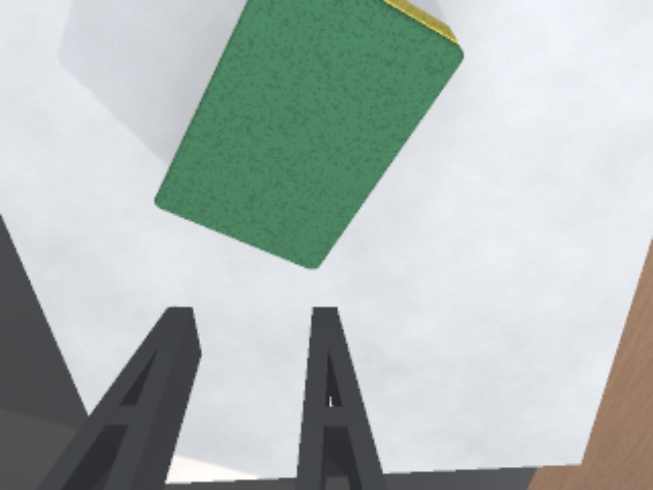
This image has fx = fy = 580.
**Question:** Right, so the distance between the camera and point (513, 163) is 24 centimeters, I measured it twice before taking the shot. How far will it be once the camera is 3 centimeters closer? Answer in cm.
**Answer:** 21 centimeters

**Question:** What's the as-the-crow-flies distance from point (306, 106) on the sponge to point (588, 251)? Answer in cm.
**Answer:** Approx. 16 centimeters

